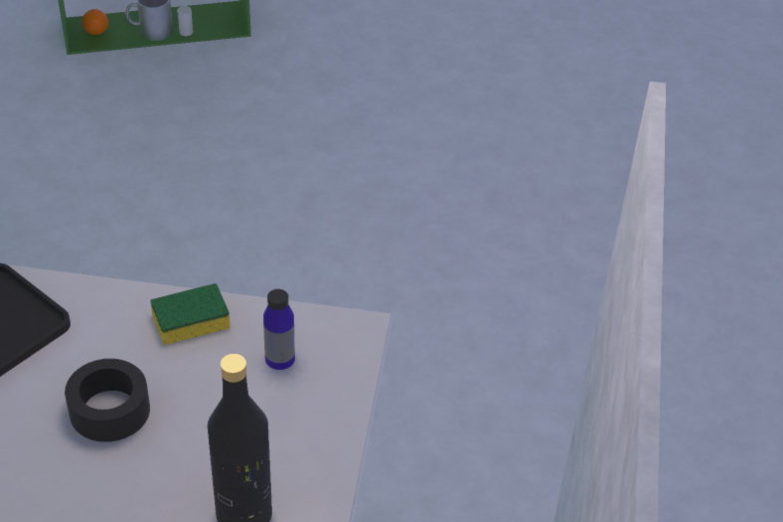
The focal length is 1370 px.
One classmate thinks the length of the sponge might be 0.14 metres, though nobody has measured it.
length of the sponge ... 0.11 metres
